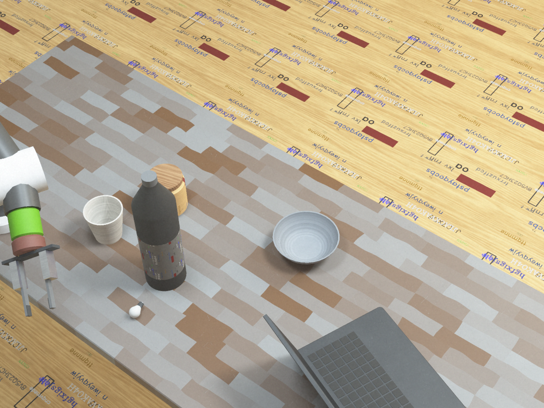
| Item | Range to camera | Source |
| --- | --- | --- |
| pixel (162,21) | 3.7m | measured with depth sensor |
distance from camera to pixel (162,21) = 3.7m
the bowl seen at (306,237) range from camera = 2m
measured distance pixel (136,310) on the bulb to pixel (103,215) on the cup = 0.3m
